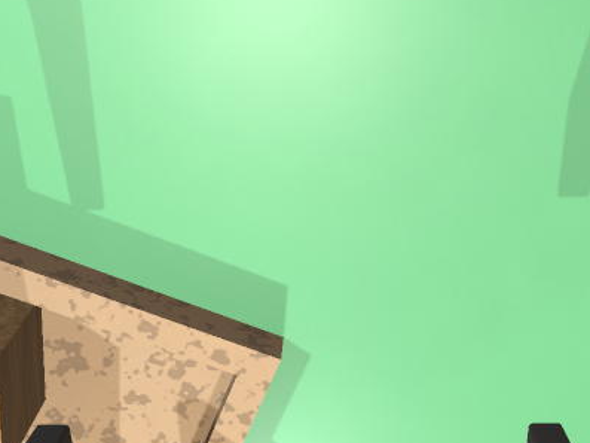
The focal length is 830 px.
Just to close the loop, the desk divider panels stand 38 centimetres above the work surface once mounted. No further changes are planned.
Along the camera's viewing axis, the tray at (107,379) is 20 centimetres out.
